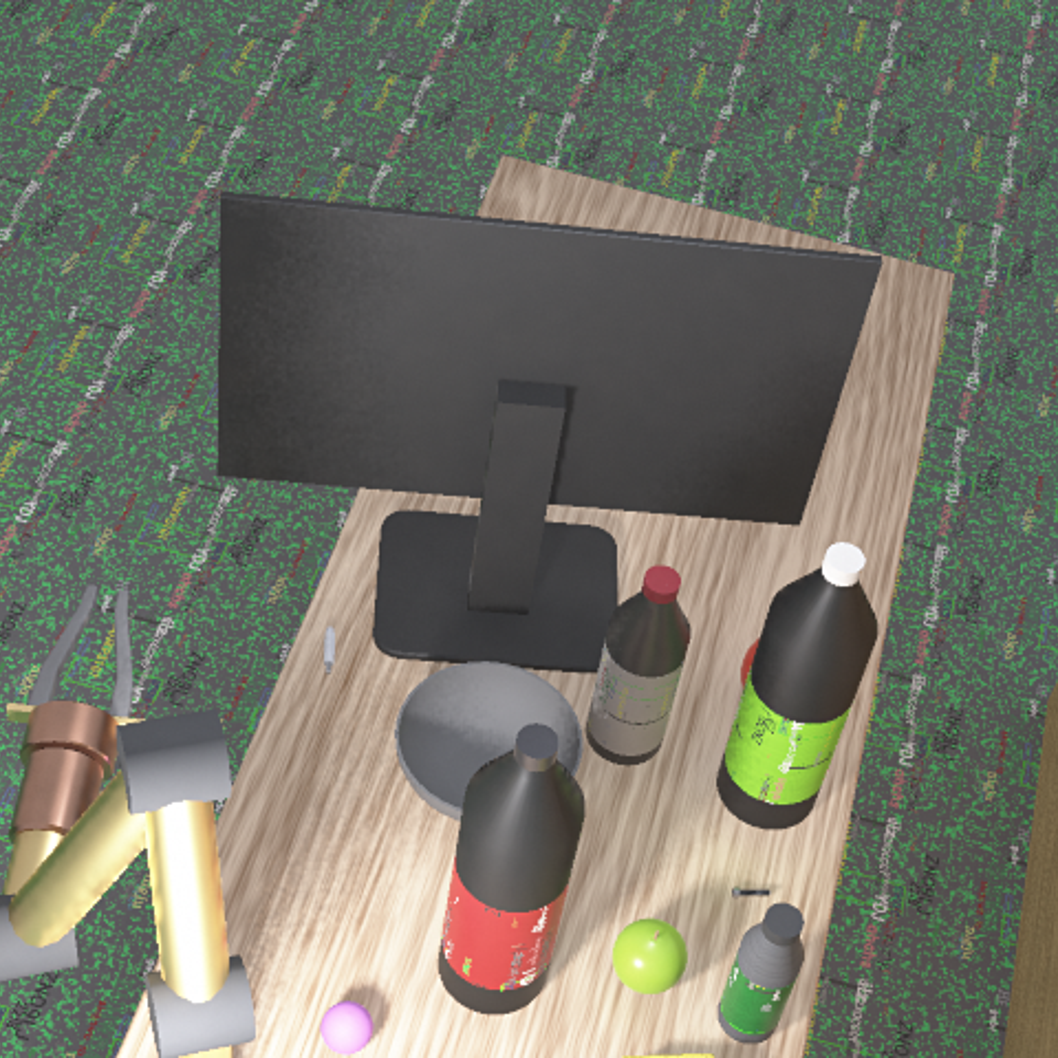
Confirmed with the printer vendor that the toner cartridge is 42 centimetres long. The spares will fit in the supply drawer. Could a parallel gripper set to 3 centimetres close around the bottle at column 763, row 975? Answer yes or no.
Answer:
no
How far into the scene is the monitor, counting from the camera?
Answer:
179 centimetres
